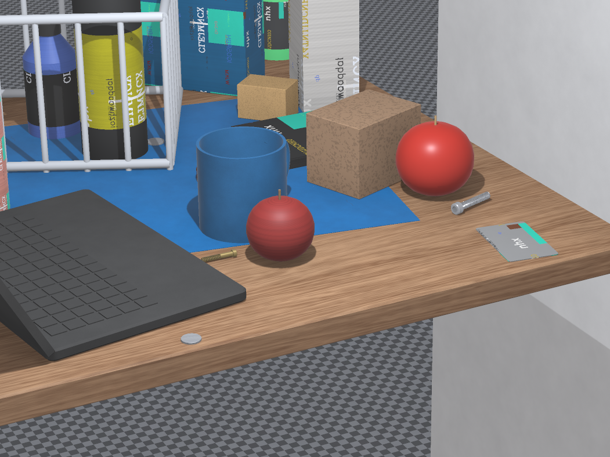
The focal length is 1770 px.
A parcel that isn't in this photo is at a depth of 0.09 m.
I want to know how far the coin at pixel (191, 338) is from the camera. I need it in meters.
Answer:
roughly 1.6 m
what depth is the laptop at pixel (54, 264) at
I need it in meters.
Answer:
roughly 1.72 m
